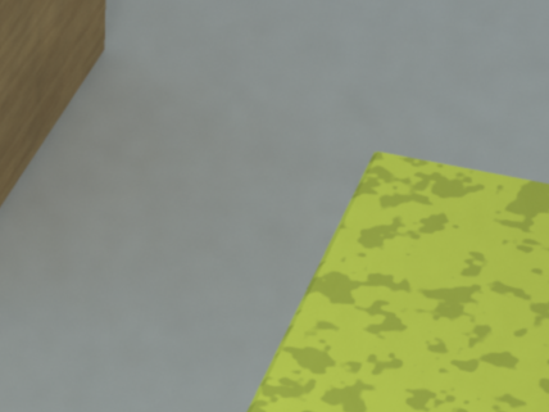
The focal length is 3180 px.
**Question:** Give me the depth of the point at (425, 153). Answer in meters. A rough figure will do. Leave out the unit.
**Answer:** 2.71

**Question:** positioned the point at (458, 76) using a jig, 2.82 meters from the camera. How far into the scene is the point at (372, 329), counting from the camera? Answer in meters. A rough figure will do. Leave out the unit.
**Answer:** 1.01

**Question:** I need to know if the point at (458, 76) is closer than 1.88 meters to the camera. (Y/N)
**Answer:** N.

